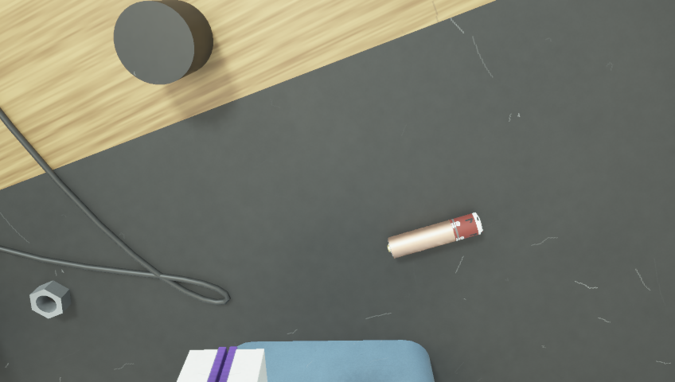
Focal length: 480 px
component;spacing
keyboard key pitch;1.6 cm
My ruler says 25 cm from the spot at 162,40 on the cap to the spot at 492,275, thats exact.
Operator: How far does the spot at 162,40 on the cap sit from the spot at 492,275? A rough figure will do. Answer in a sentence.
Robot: As the crow flies, the spot at 162,40 on the cap to the spot at 492,275 is 25 cm.
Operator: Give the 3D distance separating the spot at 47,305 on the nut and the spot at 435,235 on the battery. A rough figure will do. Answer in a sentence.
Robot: Between the spot at 47,305 on the nut and the spot at 435,235 on the battery, the distance is 28 cm.
